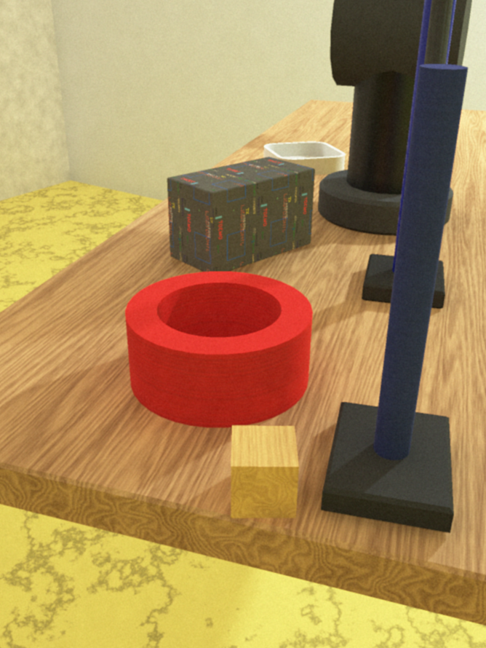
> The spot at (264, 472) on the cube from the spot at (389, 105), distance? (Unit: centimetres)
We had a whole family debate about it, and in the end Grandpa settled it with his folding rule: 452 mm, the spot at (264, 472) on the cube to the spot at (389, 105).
45.2 cm
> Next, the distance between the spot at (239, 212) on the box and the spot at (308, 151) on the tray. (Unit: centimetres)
43.2 cm
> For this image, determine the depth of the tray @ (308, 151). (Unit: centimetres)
95.2 cm
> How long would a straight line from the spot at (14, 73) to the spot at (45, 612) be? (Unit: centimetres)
314.6 cm
